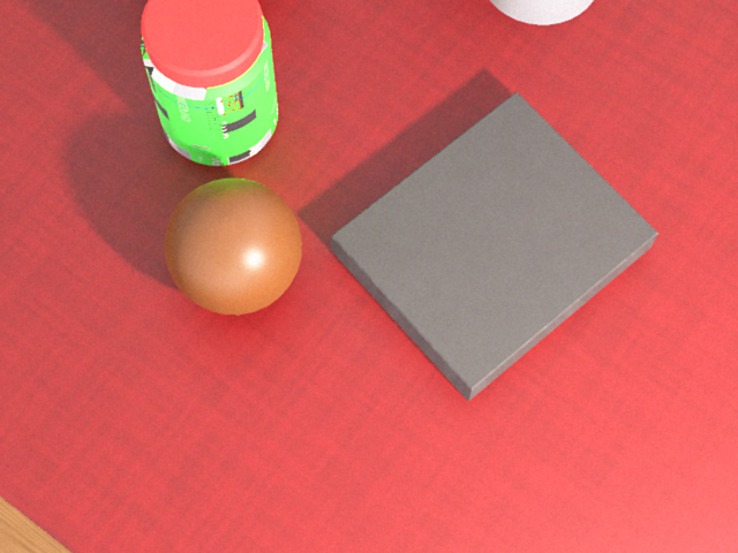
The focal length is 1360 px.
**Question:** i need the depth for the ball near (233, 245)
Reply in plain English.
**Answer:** The range from the camera to the ball near (233, 245) is 63.2 cm.

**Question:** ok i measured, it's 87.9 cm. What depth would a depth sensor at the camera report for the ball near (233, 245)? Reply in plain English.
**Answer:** The ball near (233, 245) sits 87.9 cm from the camera.

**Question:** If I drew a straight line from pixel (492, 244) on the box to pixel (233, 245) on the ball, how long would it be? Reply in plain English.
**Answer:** Measured point to point, pixel (492, 244) on the box and pixel (233, 245) on the ball are 18.6 cm apart.

